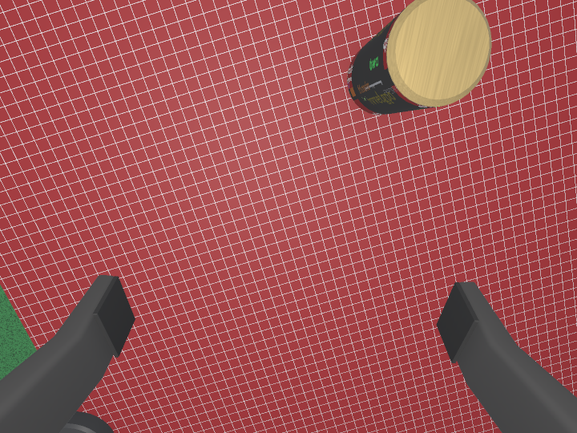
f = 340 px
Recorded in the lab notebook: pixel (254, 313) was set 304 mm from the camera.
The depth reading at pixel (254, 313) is 304 mm.
